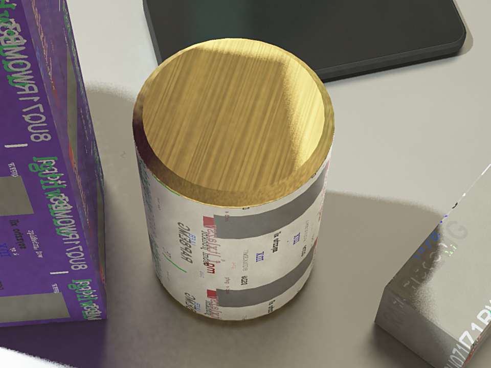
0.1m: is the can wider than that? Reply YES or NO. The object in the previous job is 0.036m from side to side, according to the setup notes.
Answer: NO
